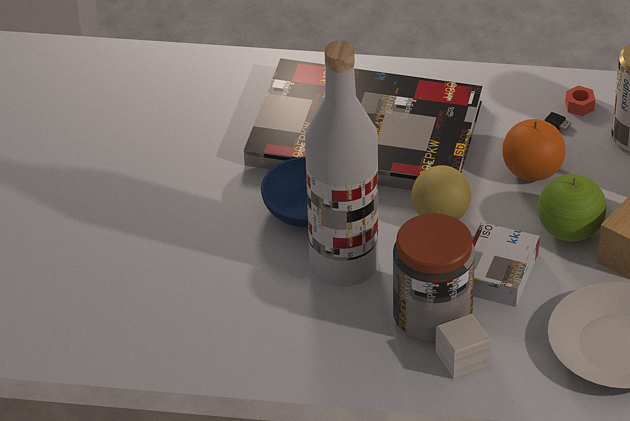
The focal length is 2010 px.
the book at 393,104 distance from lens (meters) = 2.4
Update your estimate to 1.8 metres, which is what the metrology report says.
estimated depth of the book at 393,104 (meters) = 1.8
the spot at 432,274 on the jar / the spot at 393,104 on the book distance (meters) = 0.3
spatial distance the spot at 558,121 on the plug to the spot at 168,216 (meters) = 0.4
